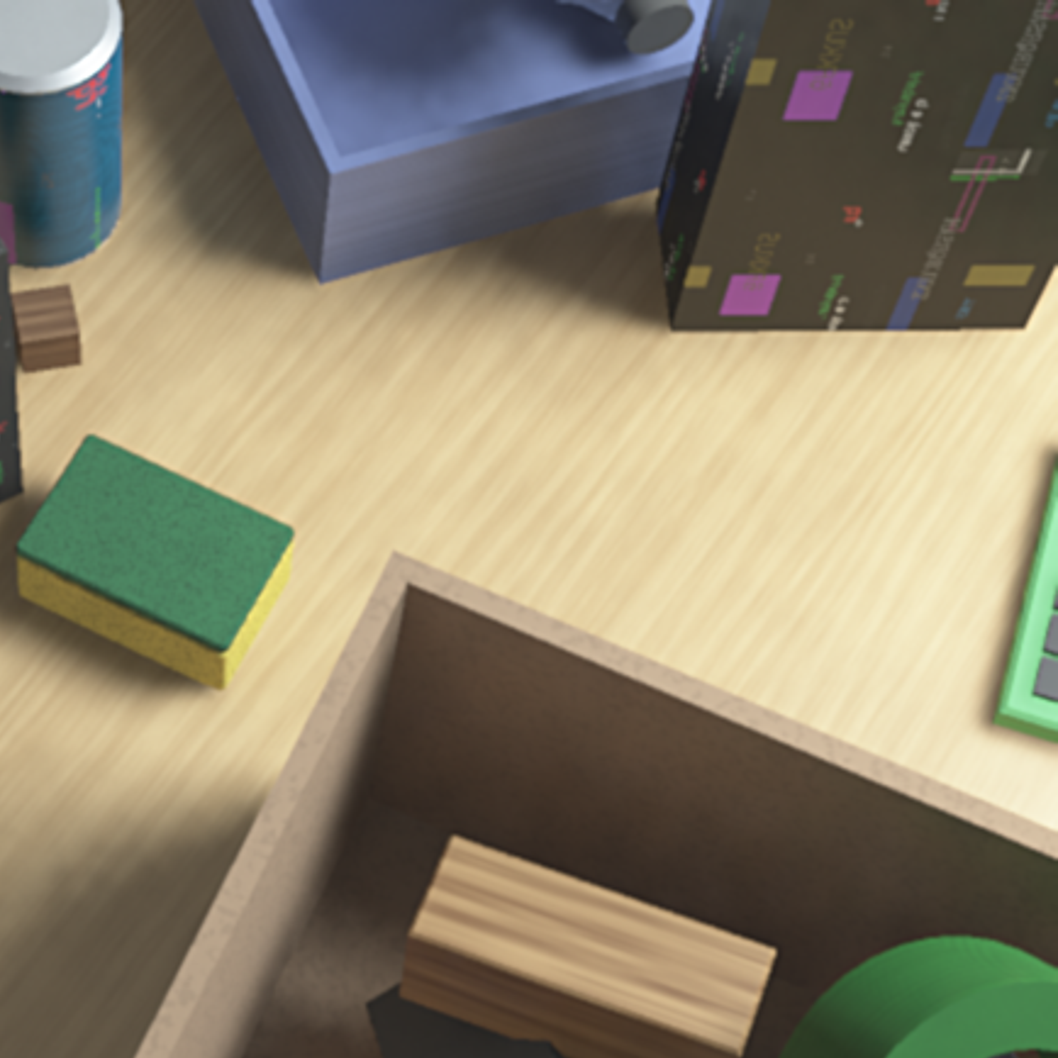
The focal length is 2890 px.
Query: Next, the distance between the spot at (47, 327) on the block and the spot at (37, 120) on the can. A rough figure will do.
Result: 9 cm
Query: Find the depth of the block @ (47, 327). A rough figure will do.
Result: 111 cm
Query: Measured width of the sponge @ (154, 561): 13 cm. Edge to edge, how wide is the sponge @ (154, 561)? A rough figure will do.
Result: 13 cm
